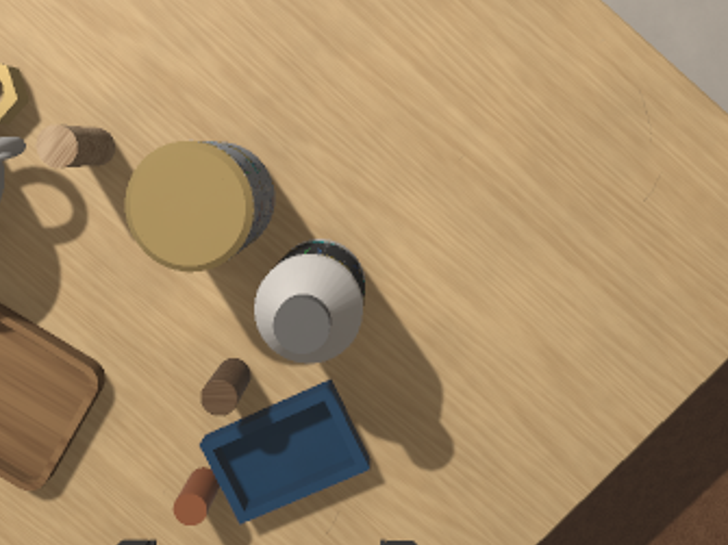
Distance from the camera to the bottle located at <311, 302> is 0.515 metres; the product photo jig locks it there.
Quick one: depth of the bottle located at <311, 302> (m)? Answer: 0.515
